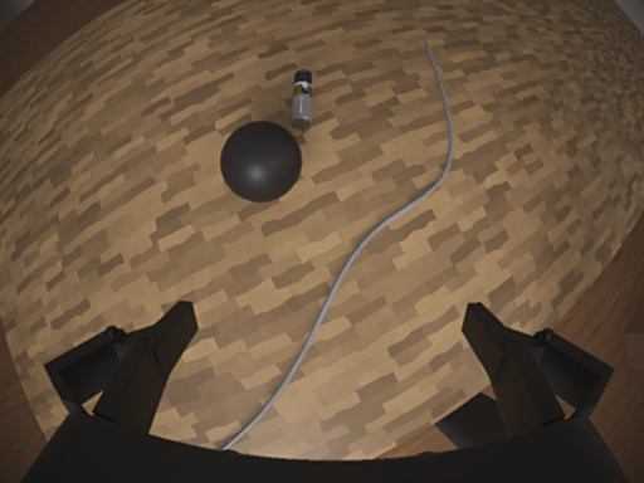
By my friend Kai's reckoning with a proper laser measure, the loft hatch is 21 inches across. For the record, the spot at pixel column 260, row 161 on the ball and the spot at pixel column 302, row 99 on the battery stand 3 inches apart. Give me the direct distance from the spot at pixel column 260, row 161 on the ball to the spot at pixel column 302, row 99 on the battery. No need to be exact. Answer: 3 inches.
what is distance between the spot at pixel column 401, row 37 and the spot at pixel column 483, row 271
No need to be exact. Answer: 9 inches.
